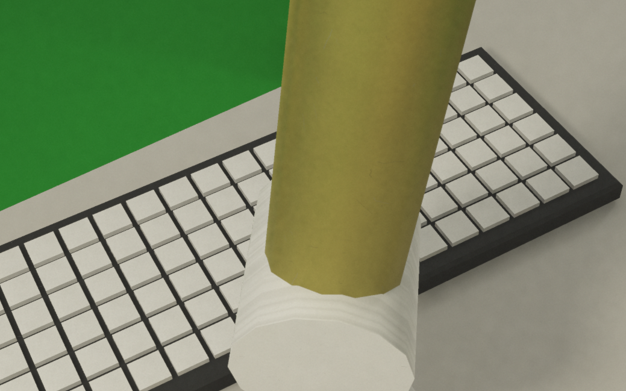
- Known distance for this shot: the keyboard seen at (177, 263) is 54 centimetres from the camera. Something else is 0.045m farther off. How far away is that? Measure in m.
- 0.585m
